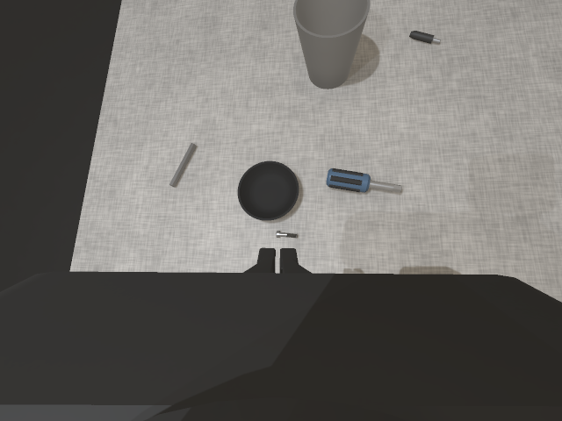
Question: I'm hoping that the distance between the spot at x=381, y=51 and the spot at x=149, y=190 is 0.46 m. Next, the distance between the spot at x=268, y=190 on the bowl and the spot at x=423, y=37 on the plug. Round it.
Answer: 0.32 m

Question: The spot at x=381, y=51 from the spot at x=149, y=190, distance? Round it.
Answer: 0.41 m

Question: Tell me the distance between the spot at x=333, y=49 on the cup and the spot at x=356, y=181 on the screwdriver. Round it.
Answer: 0.16 m

